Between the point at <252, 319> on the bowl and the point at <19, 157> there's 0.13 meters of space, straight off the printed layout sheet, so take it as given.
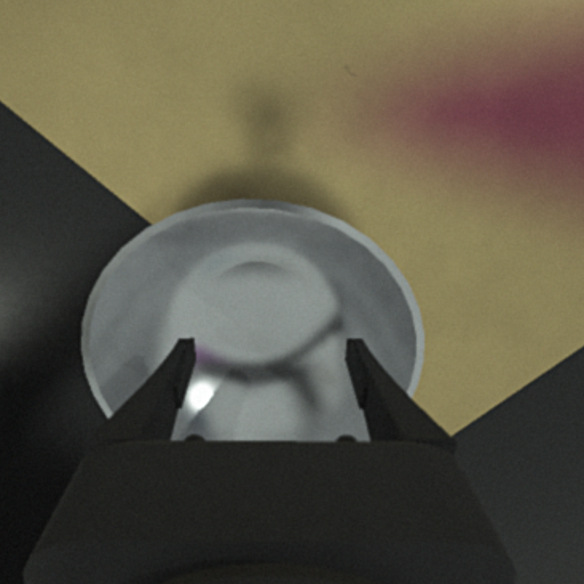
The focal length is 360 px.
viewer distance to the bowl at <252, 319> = 0.187 meters
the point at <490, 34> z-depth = 0.139 meters
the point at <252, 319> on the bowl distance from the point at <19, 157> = 0.13 meters
